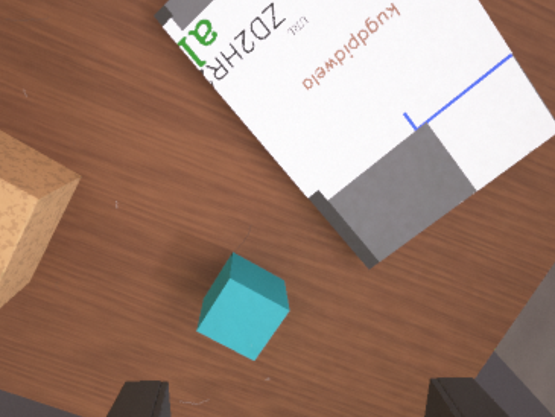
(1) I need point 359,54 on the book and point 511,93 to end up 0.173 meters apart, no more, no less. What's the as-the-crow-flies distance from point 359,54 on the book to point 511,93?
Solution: approx. 0.077 meters
